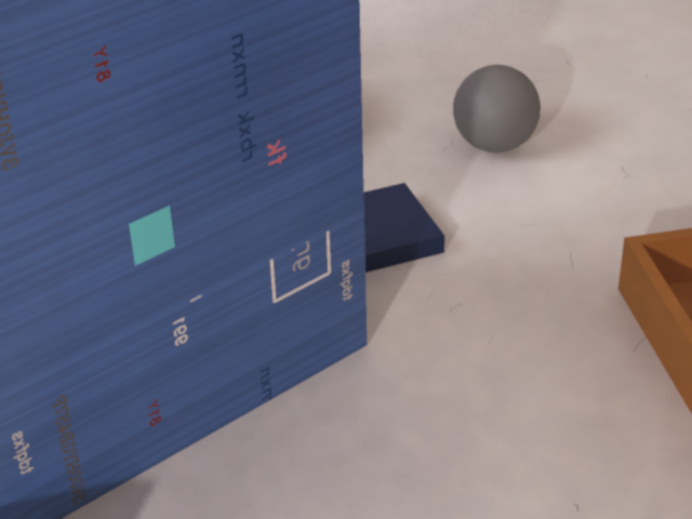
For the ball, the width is 4.1 centimeters.
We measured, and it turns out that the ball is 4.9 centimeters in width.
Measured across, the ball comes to 4.9 centimeters.
